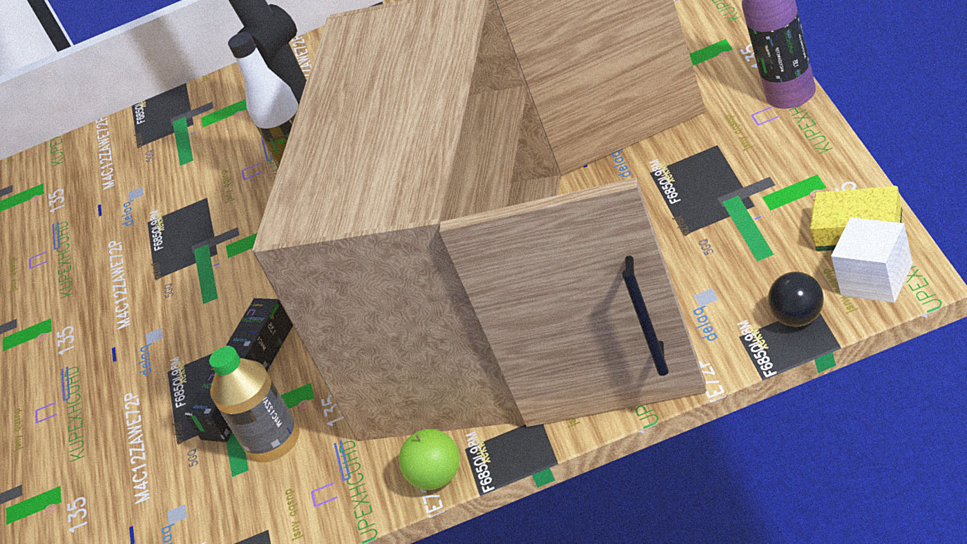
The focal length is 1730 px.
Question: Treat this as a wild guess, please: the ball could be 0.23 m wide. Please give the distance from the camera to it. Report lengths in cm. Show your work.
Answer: True size ≈ 5.6 cm
Edges: (776, 279), (815, 318)
Apparent size = √((815 − 776)² + (318 − 279)²) = 55 px
Depth = focal length × true size / apparent size = 1730 × 5.6 / 55 = 176.1 cm
